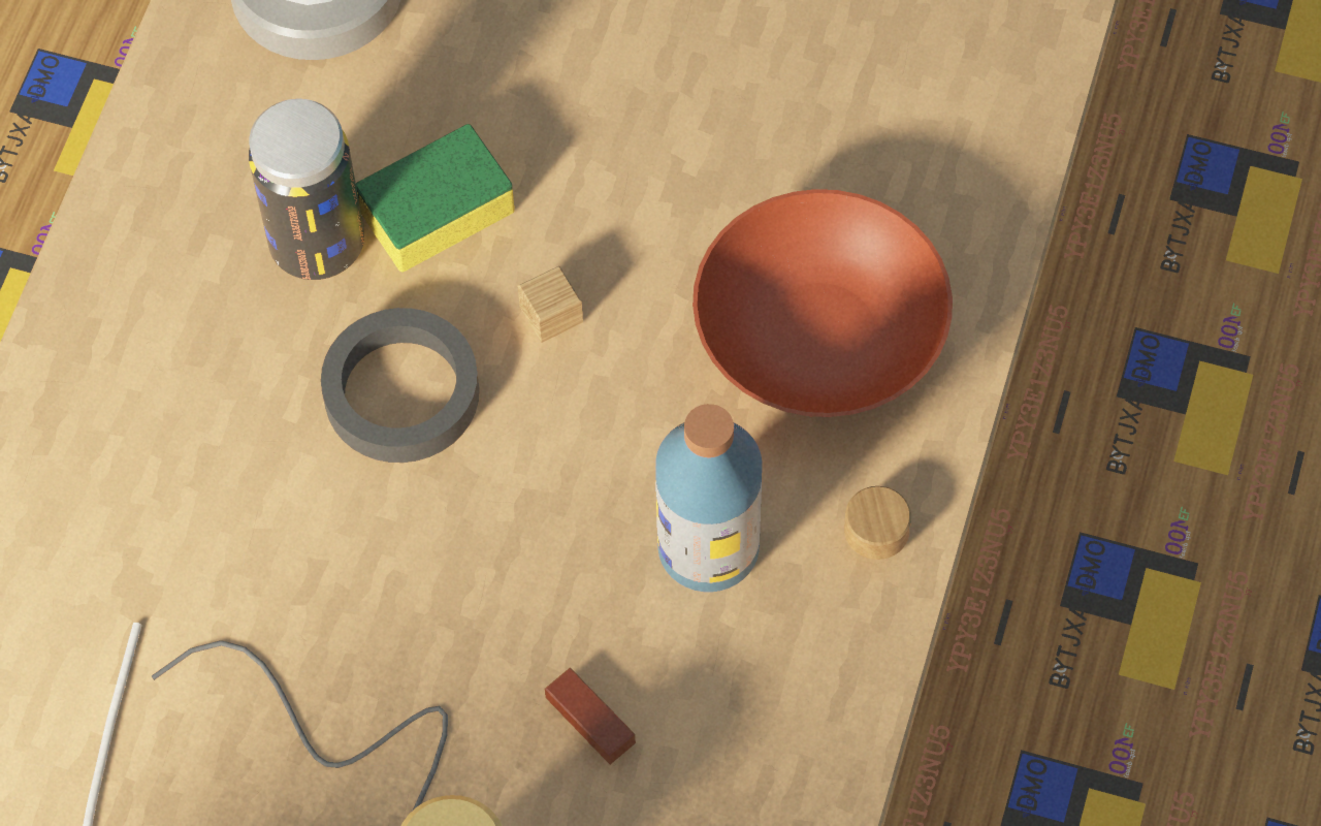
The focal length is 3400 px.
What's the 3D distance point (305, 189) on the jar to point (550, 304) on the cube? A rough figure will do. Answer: Approx. 0.2 meters
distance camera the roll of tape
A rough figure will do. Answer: Approx. 2.3 meters
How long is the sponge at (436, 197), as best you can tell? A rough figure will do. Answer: Approx. 0.1 meters
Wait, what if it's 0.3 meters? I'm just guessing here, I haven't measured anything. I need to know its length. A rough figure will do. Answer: Approx. 0.1 meters
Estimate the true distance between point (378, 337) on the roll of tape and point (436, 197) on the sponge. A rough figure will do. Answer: Approx. 0.1 meters
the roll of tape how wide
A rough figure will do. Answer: Approx. 0.1 meters
